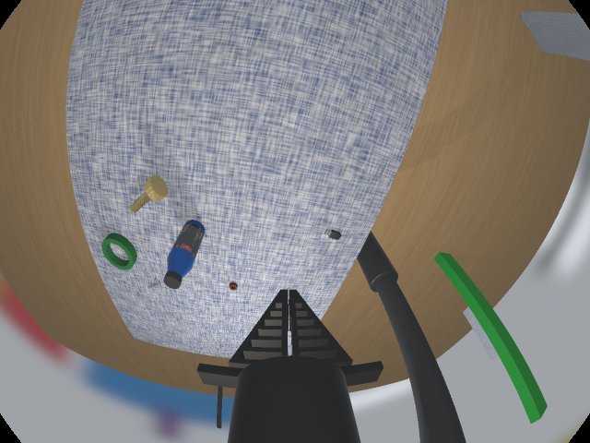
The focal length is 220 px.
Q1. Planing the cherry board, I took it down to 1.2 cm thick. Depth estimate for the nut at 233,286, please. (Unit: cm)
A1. 54

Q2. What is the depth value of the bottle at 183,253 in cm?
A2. 34.1

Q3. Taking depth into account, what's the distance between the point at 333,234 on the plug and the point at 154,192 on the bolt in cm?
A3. 37.1

